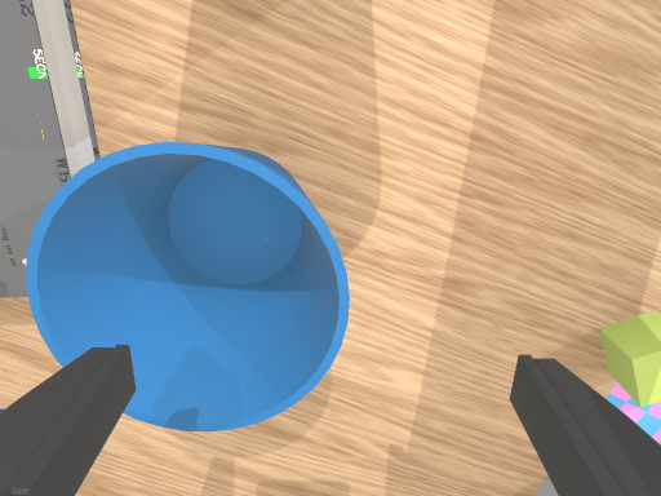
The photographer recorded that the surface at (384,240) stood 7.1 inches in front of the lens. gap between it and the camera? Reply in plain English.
The camera sees the surface at (384,240) at a depth of 7.1 inches.
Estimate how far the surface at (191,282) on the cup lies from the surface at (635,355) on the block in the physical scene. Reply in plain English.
The 3D distance between the surface at (635,355) on the block and the surface at (191,282) on the cup comes to 6.4 inches.
